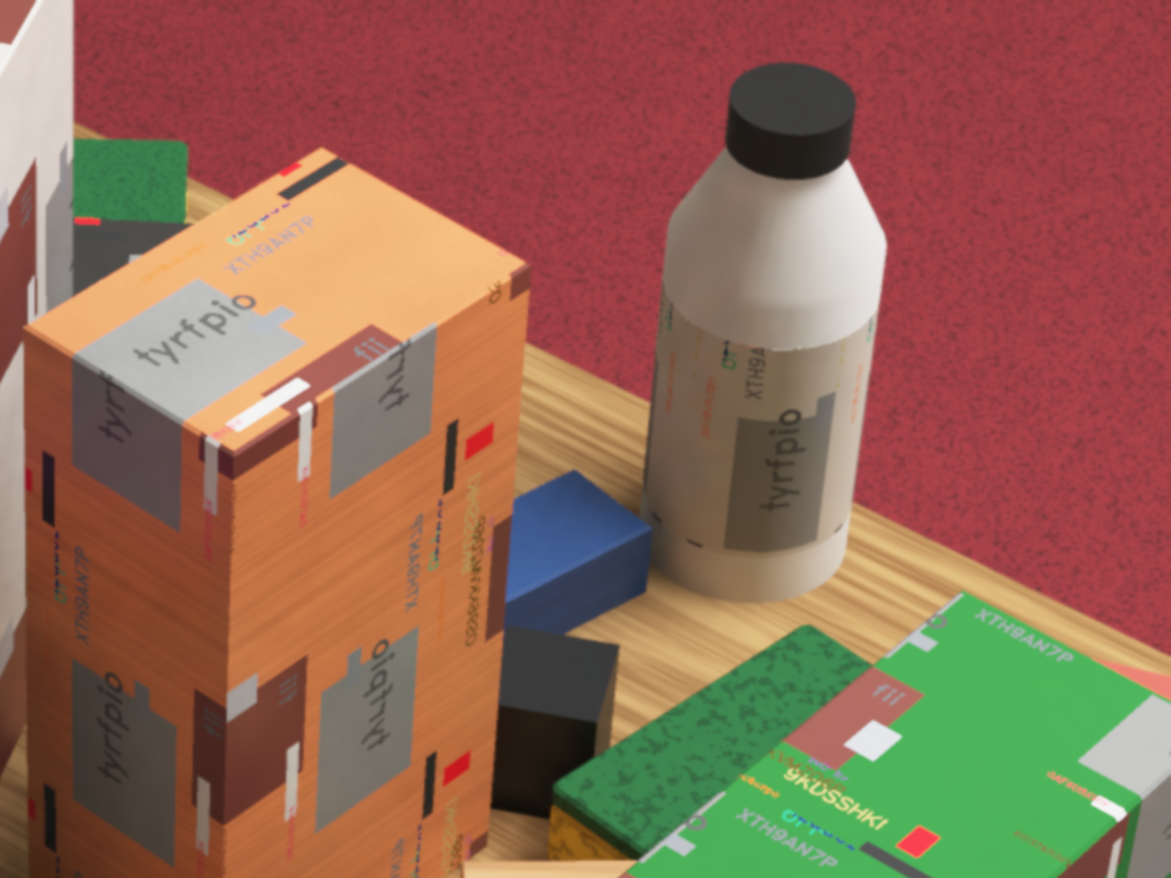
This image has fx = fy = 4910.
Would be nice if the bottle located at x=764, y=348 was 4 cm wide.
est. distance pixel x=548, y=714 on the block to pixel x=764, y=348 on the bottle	11 cm
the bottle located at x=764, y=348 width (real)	5 cm
